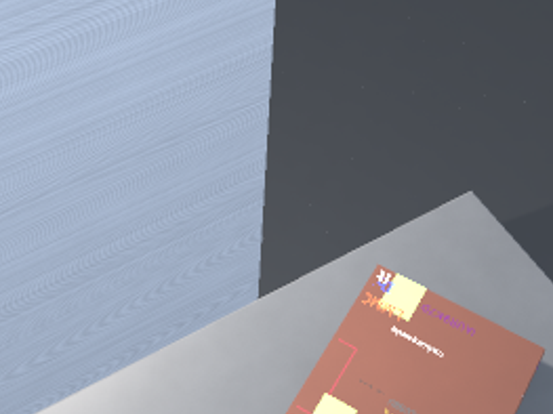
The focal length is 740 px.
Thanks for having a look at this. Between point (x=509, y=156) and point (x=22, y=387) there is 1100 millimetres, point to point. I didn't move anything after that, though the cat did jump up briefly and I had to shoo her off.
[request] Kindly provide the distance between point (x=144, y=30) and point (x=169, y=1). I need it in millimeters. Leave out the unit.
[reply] 35
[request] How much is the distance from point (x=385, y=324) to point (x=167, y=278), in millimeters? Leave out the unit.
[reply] 613
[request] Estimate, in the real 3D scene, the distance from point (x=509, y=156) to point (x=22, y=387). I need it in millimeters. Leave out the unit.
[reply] 1100
